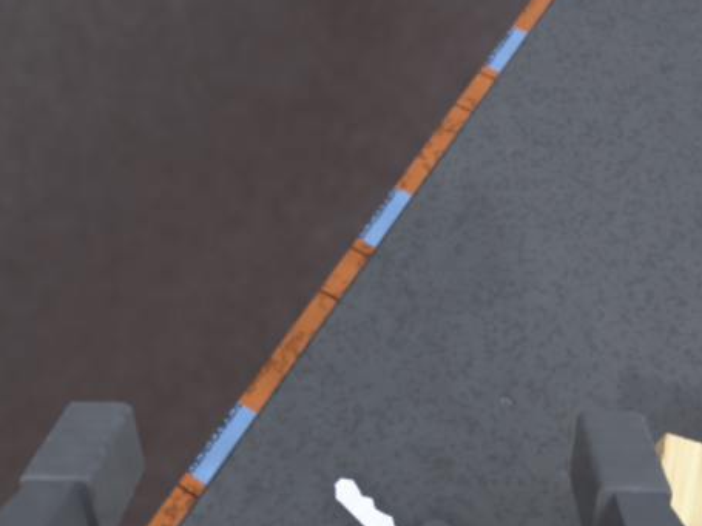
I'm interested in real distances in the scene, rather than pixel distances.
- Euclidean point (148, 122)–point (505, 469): 44 cm
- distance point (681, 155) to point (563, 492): 15 cm
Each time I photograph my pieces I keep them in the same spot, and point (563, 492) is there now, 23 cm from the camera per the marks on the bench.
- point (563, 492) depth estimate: 23 cm
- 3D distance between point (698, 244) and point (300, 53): 53 cm
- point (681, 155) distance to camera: 29 cm
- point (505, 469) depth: 24 cm
